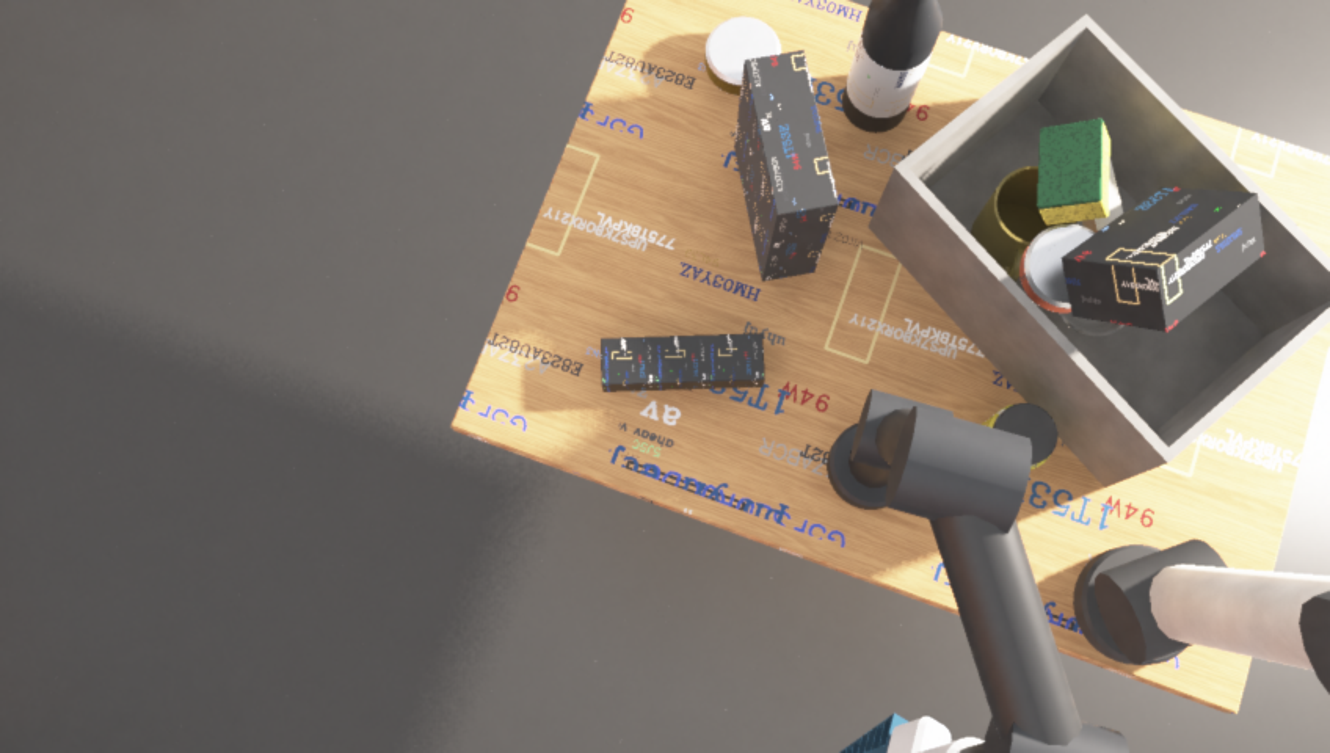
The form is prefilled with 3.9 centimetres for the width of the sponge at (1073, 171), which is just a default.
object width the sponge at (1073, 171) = 6.5 centimetres.
